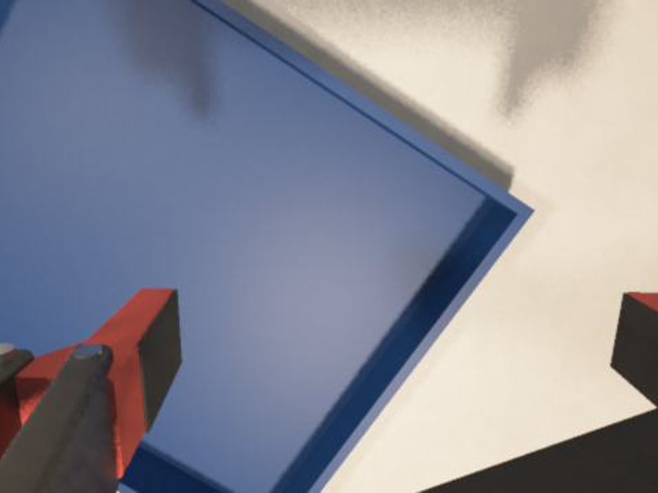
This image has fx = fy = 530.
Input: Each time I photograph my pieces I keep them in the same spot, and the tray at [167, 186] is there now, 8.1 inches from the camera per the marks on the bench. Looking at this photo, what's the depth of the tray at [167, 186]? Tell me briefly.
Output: The answer is 8.1 inches.
